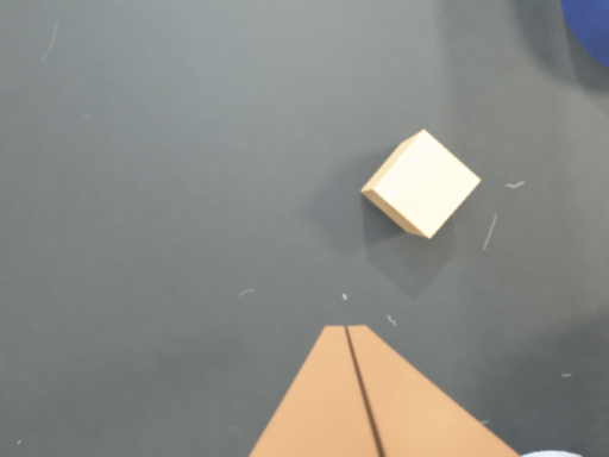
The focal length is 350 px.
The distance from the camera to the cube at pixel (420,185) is 5.2 inches.
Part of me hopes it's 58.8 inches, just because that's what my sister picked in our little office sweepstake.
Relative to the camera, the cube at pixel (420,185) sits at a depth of 5.2 inches.
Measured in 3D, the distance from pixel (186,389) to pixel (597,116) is 9.1 inches.
